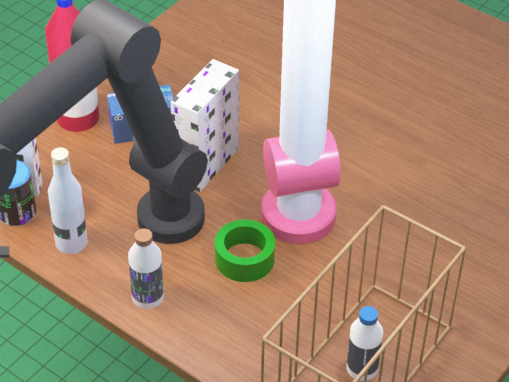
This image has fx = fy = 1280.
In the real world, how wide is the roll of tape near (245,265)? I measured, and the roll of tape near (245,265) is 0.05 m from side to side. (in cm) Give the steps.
True size: about 5.0 cm (given)
So the width is 5.0 cm.
